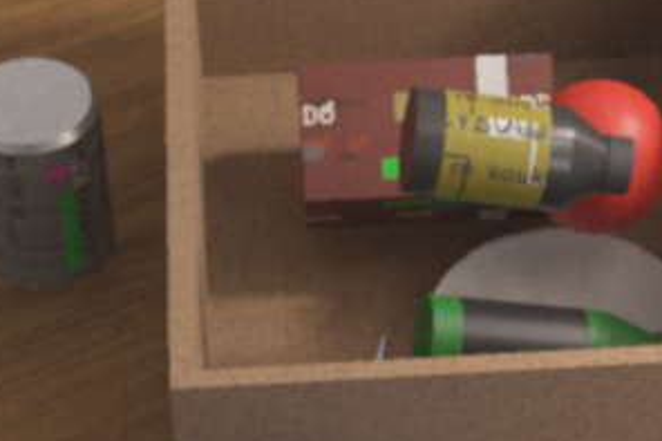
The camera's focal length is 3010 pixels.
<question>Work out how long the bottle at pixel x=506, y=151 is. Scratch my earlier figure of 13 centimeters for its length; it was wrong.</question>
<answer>Looks like 12 centimeters.</answer>
